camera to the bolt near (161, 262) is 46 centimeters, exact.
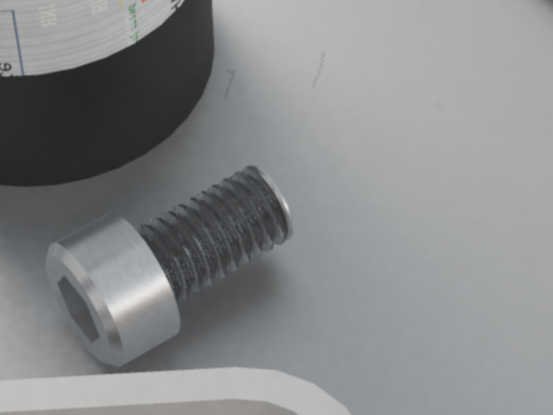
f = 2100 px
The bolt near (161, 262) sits 46 centimeters from the camera.
